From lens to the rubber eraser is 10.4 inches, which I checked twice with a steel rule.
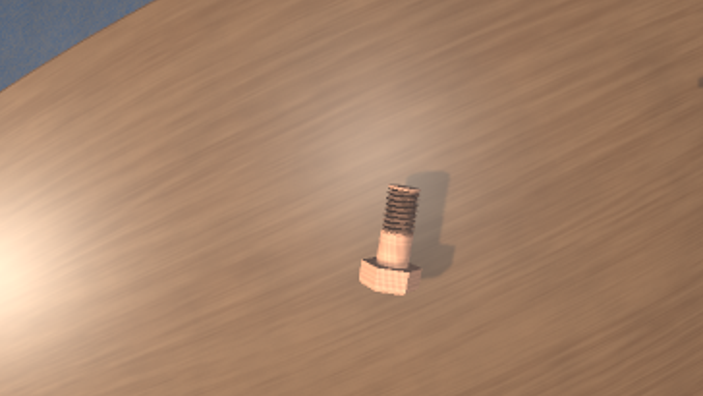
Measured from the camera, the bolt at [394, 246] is 13.2 inches away.
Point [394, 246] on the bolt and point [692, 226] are 8.2 inches apart.
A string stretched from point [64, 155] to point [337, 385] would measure 9.2 inches.
